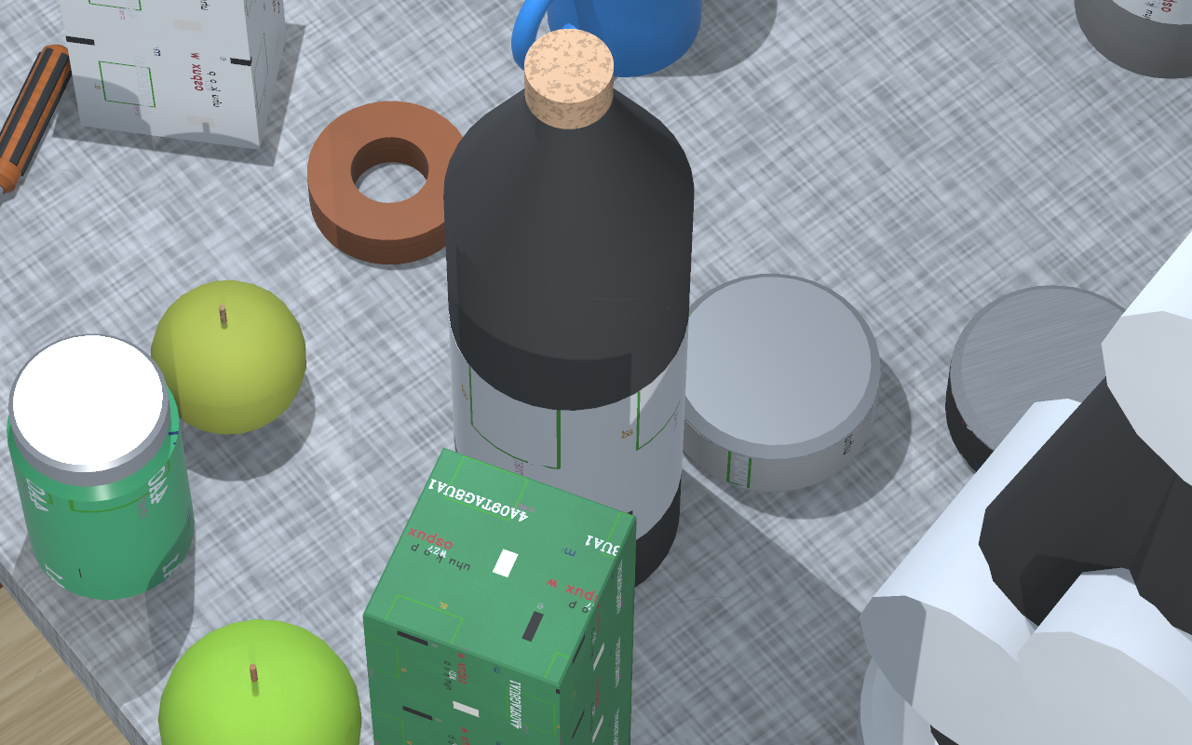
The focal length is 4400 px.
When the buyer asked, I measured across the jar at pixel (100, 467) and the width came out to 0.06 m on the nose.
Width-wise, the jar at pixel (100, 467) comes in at 0.06 m.
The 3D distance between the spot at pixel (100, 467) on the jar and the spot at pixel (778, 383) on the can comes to 0.26 m.
